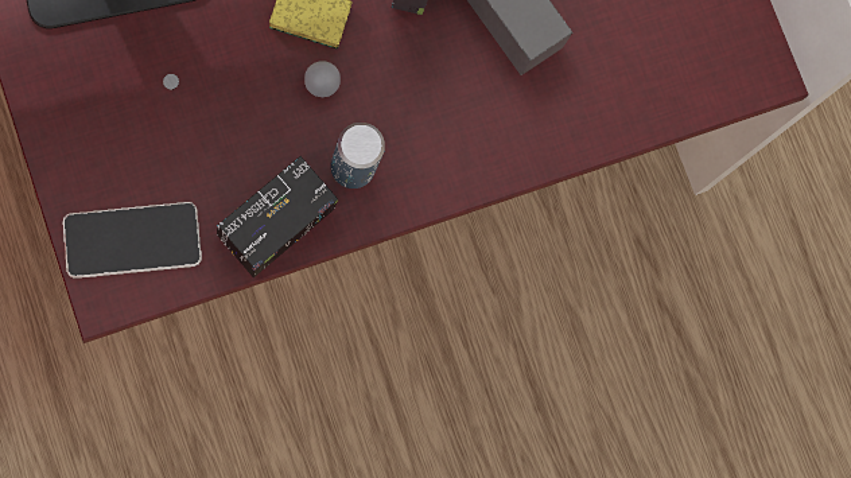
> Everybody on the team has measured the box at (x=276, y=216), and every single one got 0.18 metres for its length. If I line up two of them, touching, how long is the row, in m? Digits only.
0.36
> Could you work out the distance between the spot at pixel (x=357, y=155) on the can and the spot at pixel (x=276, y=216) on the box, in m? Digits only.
0.17
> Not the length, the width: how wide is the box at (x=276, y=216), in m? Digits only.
0.1
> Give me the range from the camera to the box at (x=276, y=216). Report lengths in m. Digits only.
3.41
